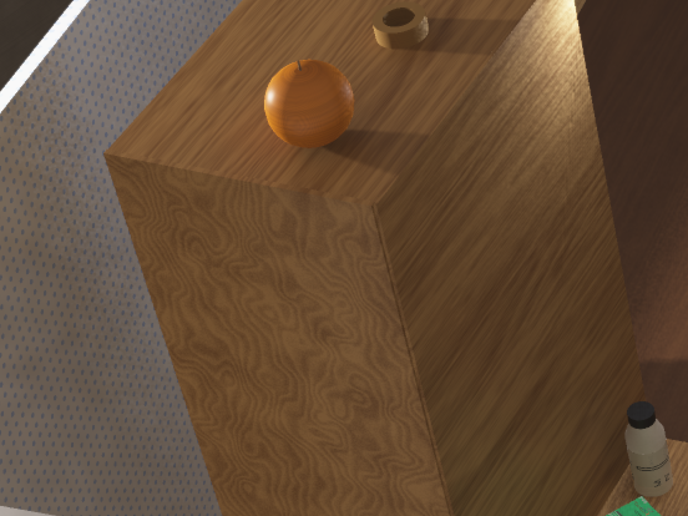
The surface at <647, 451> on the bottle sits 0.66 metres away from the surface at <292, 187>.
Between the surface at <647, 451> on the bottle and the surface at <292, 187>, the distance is 0.66 metres.
